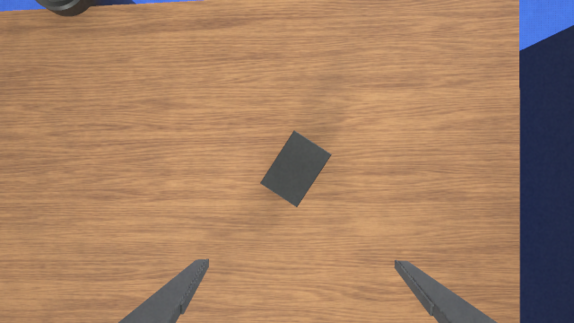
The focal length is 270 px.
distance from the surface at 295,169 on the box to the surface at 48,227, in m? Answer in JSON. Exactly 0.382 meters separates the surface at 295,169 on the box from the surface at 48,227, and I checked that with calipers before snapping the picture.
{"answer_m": 0.382}

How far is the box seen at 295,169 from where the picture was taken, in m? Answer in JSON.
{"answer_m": 0.297}

